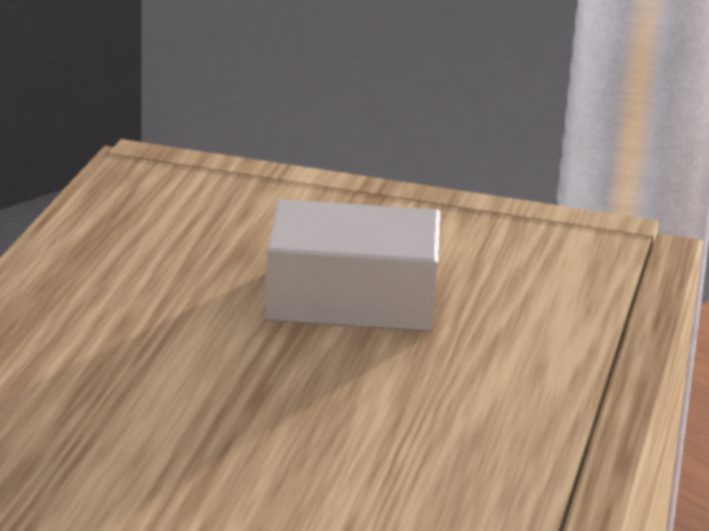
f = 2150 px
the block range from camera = 57.5 centimetres
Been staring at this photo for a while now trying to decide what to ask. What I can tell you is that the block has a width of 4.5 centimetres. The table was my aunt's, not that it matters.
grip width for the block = 4.5 centimetres
